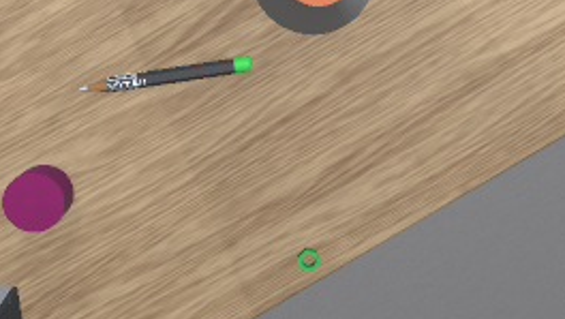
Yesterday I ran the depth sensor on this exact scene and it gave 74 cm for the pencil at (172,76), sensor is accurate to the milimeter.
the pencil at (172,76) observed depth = 74 cm
